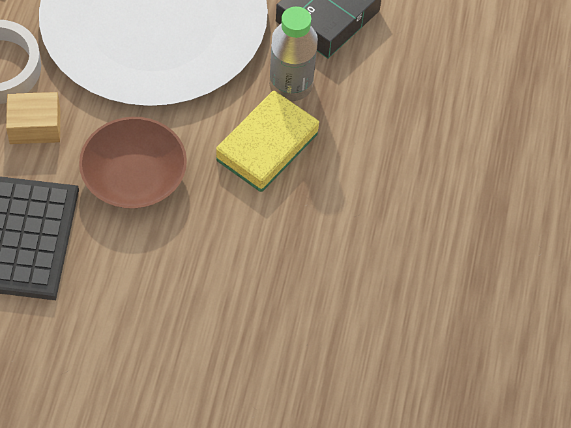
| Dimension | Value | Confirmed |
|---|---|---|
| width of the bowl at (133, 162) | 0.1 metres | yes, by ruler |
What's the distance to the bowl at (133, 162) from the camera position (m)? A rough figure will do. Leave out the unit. 1.4
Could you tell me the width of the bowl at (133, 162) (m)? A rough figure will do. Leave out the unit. 0.1
